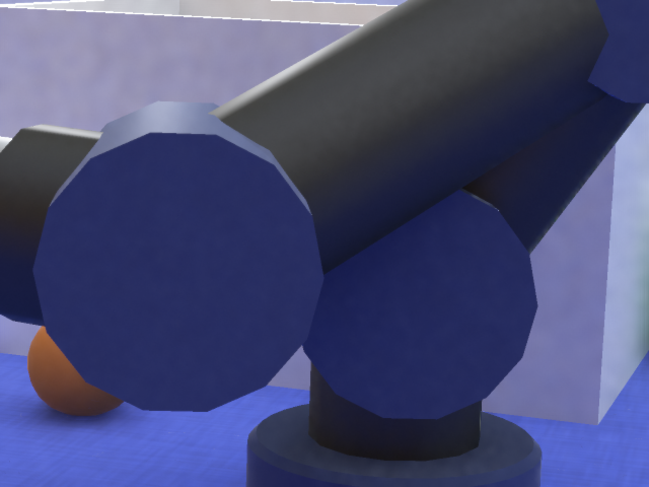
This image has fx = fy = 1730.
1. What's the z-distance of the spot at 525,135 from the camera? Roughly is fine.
About 29 inches.
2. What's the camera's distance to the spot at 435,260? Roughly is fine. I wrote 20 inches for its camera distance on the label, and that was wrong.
About 30 inches.
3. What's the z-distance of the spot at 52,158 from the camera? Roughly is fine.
About 27 inches.
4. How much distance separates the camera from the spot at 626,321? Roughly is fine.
About 42 inches.
